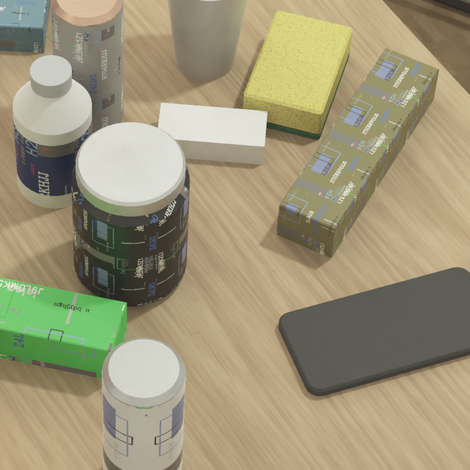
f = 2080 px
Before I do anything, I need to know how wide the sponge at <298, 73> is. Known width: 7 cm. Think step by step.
Real size = 7.0 cm (from the question)
There's nothing to calculate: the width is 7.0 cm.
